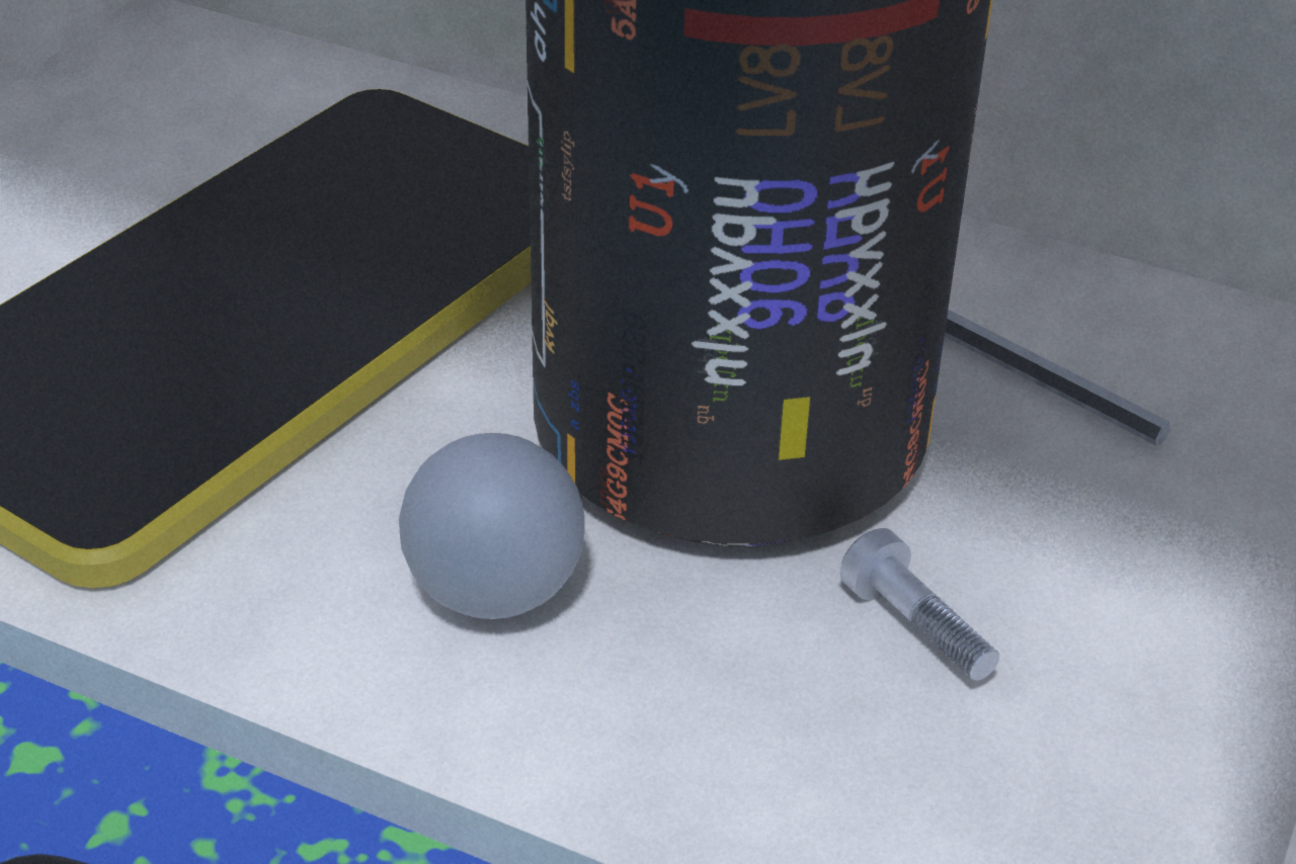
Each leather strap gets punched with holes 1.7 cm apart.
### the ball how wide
Around 2.8 cm, I'd say.

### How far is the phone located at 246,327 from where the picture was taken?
That's 36.8 cm.

